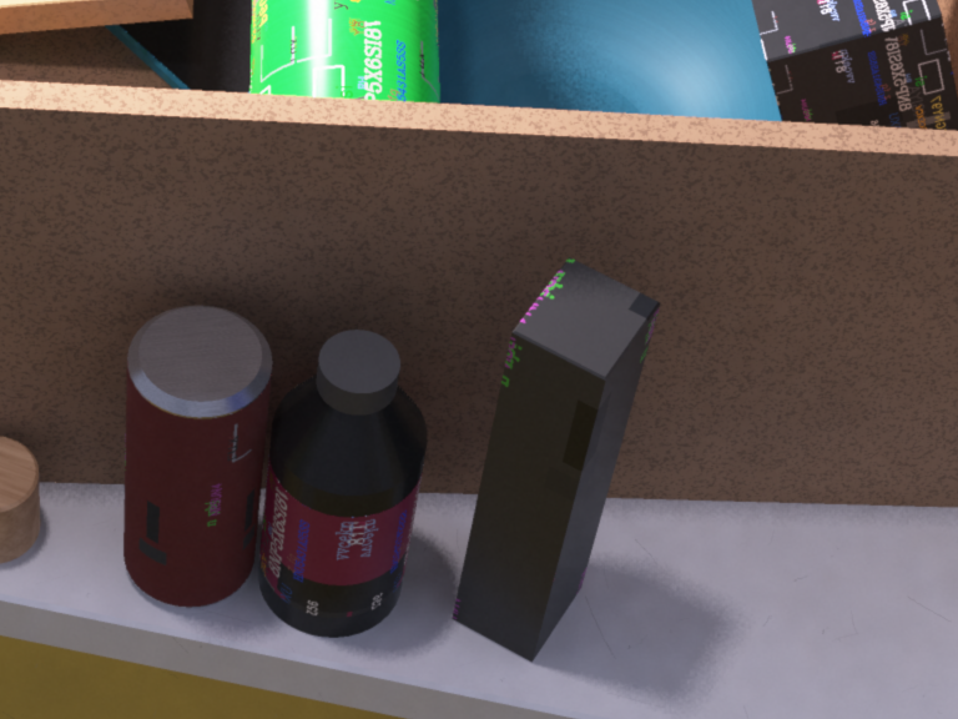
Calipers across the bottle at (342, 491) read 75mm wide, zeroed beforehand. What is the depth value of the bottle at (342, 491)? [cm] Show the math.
Physical size = 7.5 cm, as given
Opposite edges: (267, 471), (417, 495)
Size in pixels = sqrt((417 - 267)^2 + (495 - 471)^2) = 152 px
Focal length: about 2400 px
Depth = focal length * physical size / size in pixels = 2400 * 7.5 / 152 = 118.4 cm
